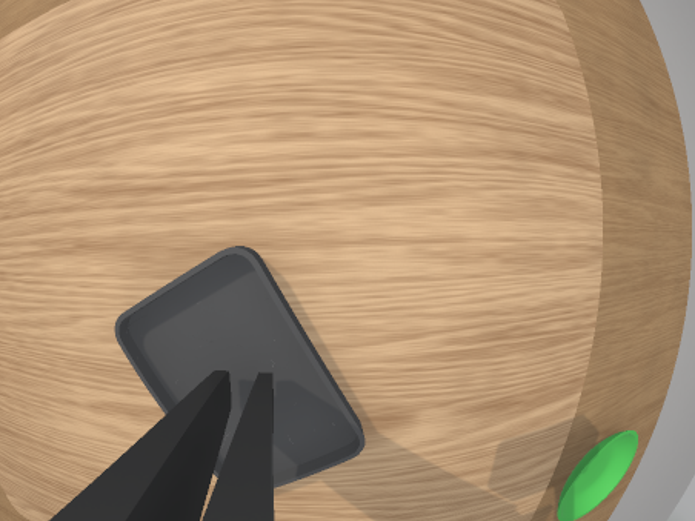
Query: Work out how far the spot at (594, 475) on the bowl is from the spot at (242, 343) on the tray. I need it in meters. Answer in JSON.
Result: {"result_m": 0.28}
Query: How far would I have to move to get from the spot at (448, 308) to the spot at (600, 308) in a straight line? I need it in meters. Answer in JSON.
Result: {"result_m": 0.106}
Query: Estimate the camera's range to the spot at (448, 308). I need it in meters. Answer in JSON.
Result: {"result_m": 0.136}
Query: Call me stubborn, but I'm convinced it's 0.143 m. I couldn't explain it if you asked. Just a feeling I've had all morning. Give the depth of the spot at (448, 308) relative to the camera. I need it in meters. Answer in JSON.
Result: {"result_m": 0.136}
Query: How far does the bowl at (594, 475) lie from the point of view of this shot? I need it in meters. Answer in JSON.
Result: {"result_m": 0.164}
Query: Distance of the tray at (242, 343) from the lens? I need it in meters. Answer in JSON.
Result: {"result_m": 0.125}
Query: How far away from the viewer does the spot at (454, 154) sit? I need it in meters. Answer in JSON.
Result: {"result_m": 0.13}
